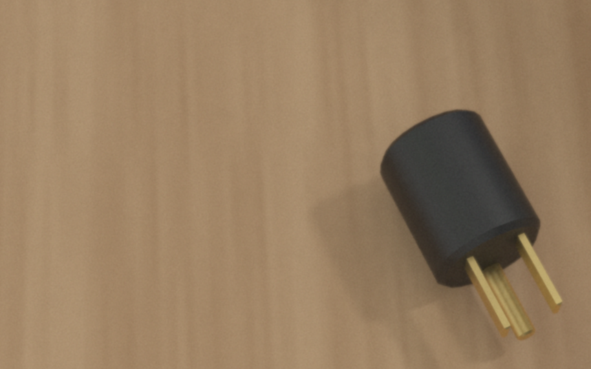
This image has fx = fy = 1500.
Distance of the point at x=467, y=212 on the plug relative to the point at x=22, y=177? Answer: 4.4 inches.
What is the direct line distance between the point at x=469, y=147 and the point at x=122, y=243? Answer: 3.4 inches.
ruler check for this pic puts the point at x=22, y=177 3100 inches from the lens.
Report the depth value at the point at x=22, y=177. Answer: 3100 inches can't be right. It looks like about 14.4 inches.
